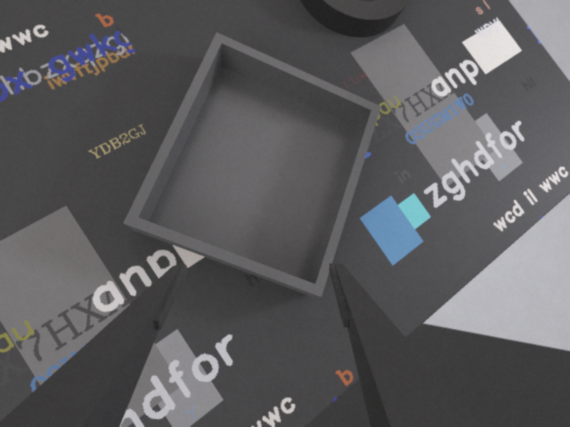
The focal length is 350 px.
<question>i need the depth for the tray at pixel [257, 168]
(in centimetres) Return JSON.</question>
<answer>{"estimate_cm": 29}</answer>
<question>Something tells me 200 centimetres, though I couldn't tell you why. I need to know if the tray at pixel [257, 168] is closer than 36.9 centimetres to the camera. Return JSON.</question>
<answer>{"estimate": true}</answer>
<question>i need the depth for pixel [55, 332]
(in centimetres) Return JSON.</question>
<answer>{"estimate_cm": 24.1}</answer>
